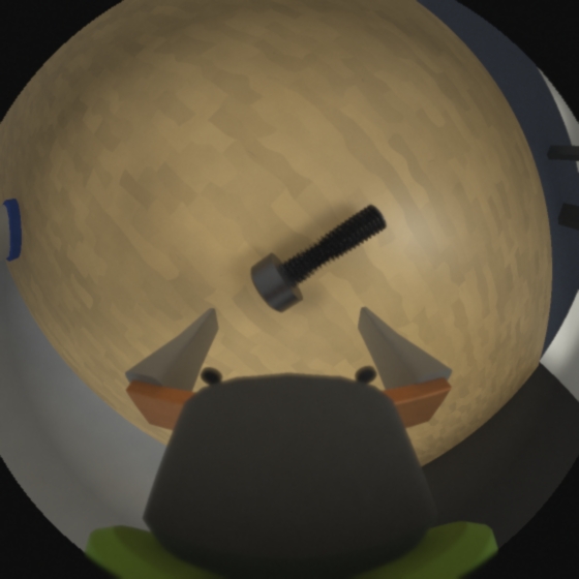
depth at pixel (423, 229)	11.5 cm.
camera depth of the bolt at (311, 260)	10.1 cm.
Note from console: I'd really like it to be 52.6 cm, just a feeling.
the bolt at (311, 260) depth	10.1 cm.
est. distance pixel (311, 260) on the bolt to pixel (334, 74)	12.3 cm.
